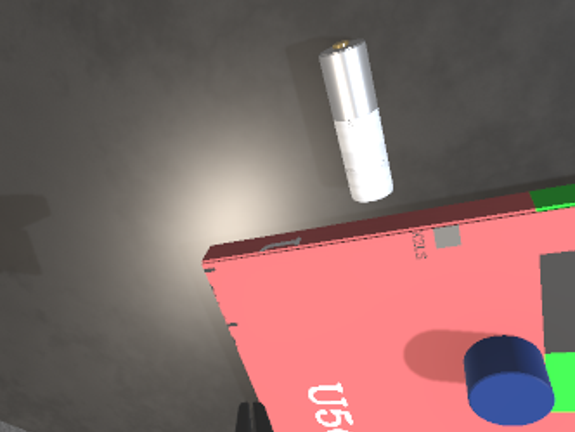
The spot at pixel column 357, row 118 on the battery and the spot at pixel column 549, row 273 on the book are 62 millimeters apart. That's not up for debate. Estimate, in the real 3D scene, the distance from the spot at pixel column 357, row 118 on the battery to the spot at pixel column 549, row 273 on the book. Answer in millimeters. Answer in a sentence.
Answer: No need to estimate: it's 62 millimeters.
